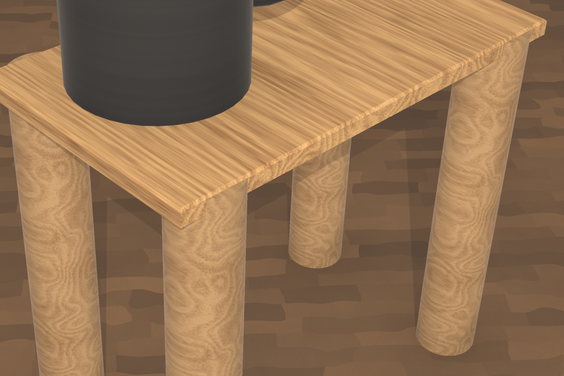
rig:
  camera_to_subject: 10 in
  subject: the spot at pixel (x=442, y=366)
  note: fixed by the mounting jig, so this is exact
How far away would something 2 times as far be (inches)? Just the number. 20
